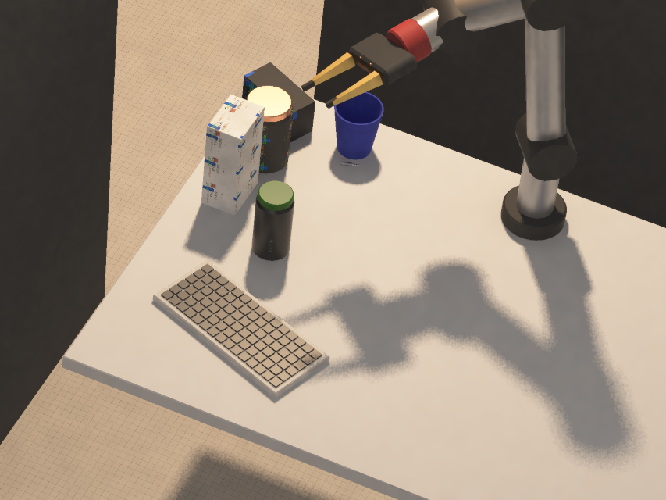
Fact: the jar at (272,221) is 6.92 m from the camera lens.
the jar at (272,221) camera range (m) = 6.92
